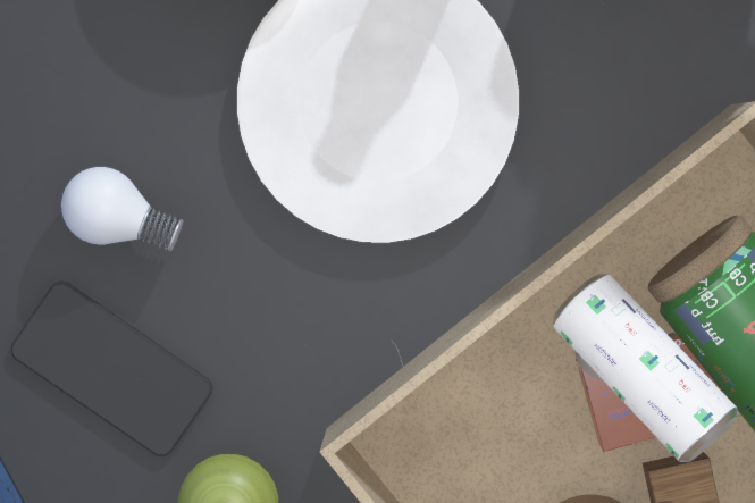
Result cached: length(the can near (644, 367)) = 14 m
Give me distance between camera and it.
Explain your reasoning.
14 m can't be right, so I'll go by the picture.
Actual size ≈ 13.6 cm
Endpoints: (574, 293), (714, 440)
Size in the image = √((714 − 574)² + (440 − 293)²) = 203 px
Focal length ≈ 2100 px
Distance = focal length × actual size / size in the image = 2100 × 13.6 / 203 = 140.7 cm
